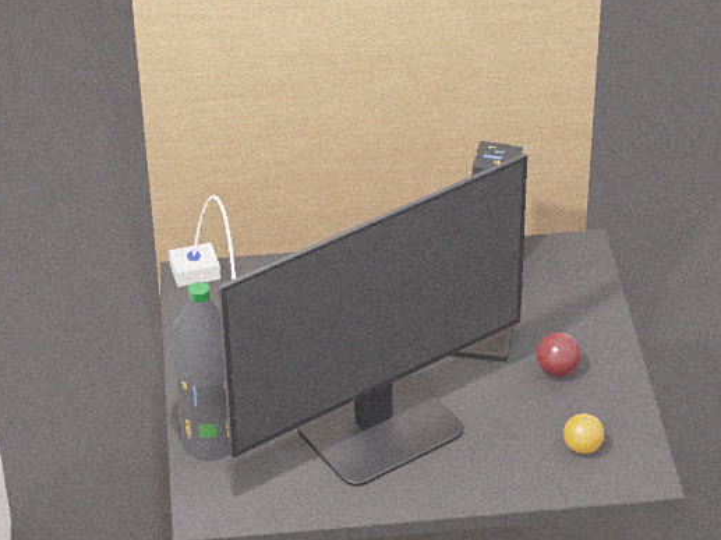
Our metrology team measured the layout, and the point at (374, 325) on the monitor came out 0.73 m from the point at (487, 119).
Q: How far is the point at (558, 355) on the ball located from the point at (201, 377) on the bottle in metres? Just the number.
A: 0.58
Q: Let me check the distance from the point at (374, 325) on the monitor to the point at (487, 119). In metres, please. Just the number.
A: 0.73
